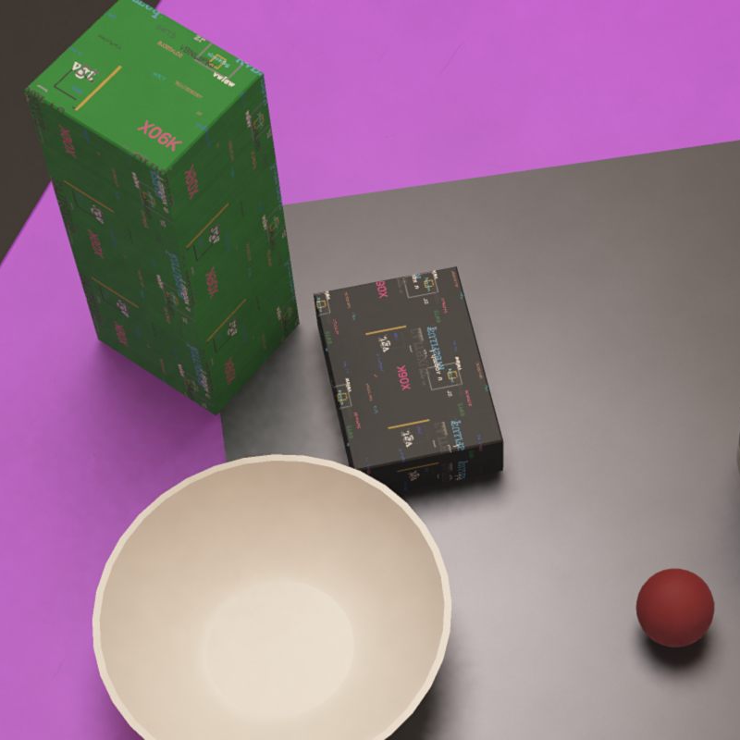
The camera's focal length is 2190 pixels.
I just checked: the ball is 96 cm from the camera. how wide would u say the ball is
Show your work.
Distance ≈ 96.0 cm (your figure)
Edge pixels: (636, 607), (713, 607)
Size in pixels = 713 - 636 = 77 px
Actual size = distance × size in pixels / focal length = 96.0 × 77 / 2190 = 3.4 cm
